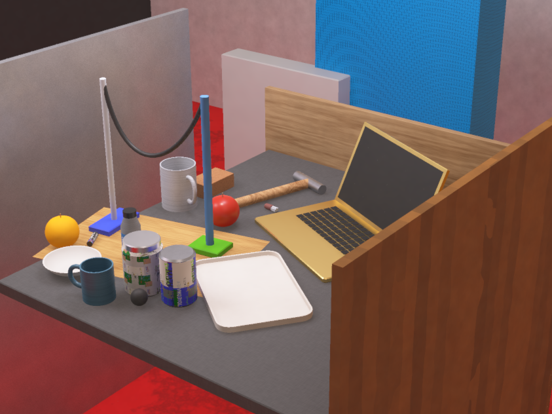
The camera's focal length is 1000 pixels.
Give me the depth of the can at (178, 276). 1.99 m
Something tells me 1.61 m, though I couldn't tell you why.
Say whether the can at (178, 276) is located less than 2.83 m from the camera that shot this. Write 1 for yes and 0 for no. 1
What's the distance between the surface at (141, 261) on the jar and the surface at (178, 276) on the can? 0.09 m
